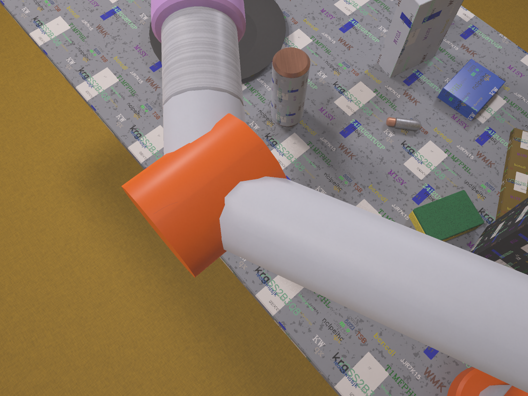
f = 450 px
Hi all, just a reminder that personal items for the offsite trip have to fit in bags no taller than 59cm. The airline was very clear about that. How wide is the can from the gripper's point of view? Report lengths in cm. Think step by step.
Distance from the camera ~ 64.5 cm
Opposite edges: (271, 86), (306, 87)
Size in the image = sqrt((306 - 271)**2 + (87 - 86)**2) = 35 px
True size = distance from the camera * size in the image / focal length = 64.5 * 35 / 450 = 5.0 cm
